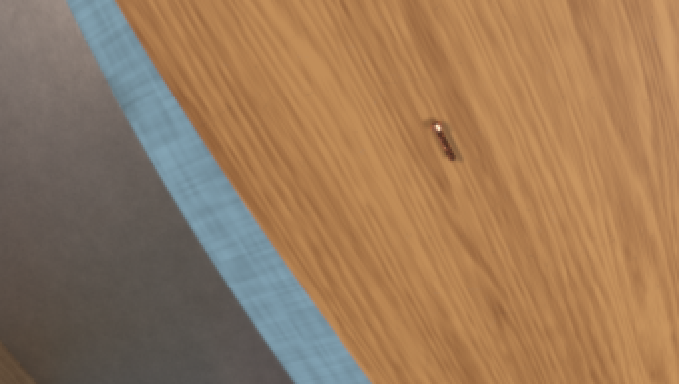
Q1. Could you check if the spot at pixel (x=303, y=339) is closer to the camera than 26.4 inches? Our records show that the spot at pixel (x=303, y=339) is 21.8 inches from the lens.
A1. Yes.

